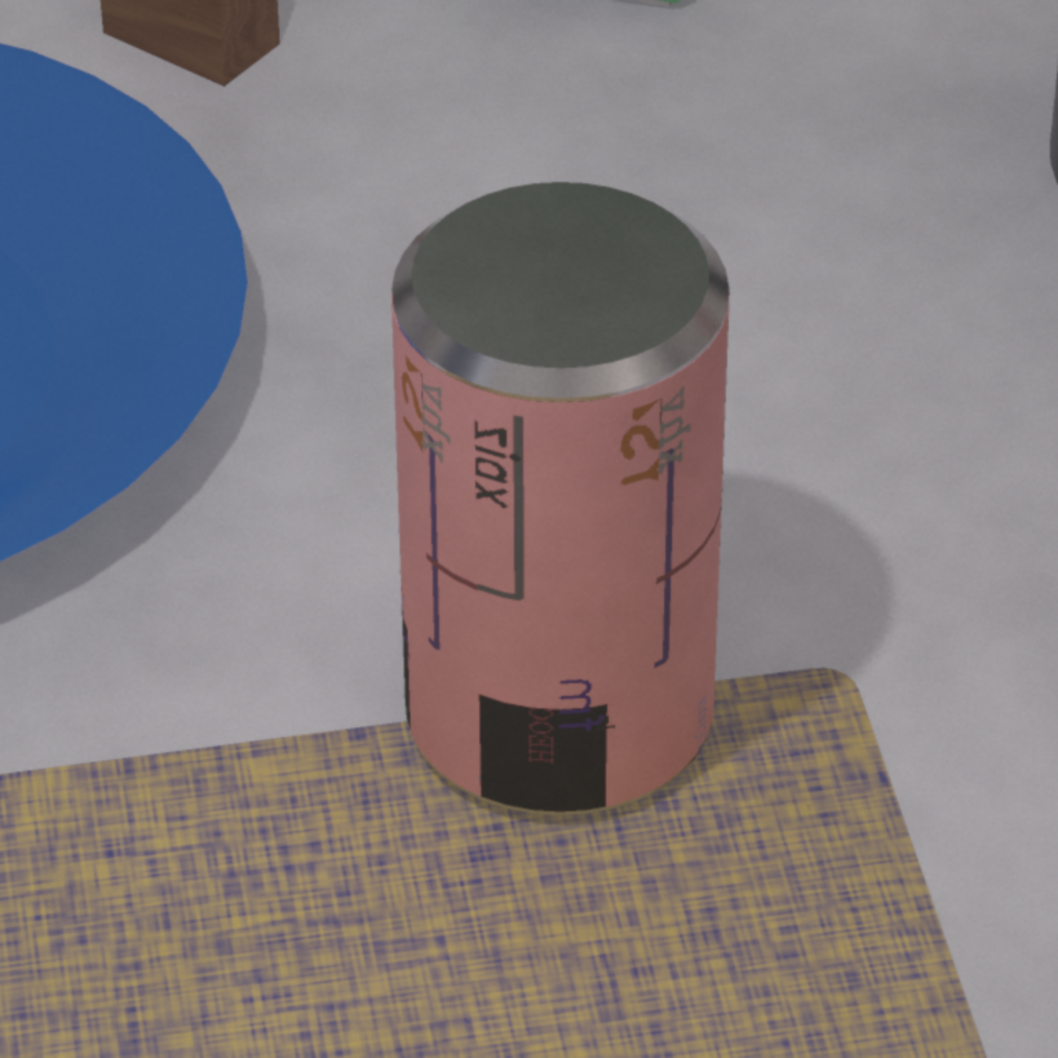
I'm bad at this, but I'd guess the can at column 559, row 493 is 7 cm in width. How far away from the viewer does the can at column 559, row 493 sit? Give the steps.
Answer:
Physical size ≈ 6.5 cm
Endpoints: (398, 498), (721, 498)
Apparent size = 721 - 398 = 323 px
Focal length ≈ 4070 px
Depth = focal length × physical size / apparent size = 4070 × 6.5 / 323 = 81.9 cm
